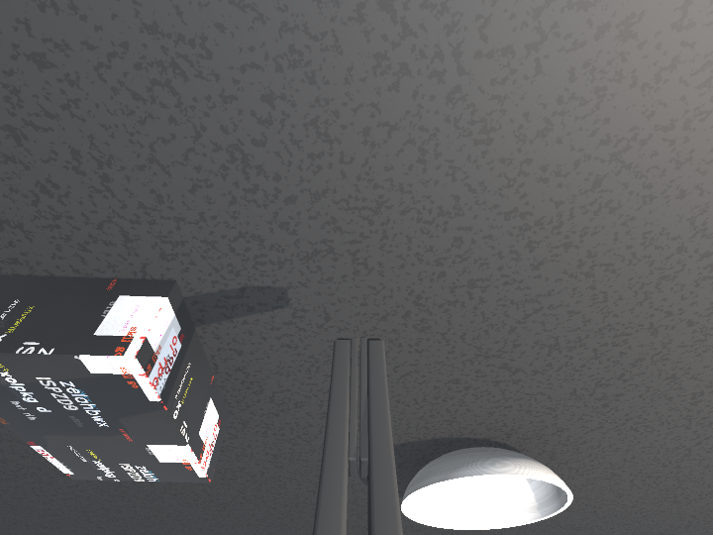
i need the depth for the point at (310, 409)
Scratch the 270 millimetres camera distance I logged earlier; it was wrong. Maybe 230 millimetres.
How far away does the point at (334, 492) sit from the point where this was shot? It's about 89 millimetres away.
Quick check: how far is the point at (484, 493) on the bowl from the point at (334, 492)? Somewhere around 264 millimetres.
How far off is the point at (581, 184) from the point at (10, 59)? roughly 175 millimetres
